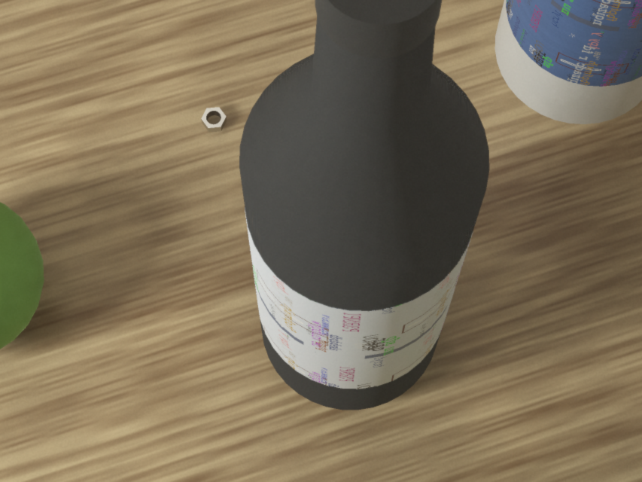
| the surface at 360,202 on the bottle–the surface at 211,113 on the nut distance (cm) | 25.2 |
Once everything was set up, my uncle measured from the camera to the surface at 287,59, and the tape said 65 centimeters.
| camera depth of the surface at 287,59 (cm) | 65 |
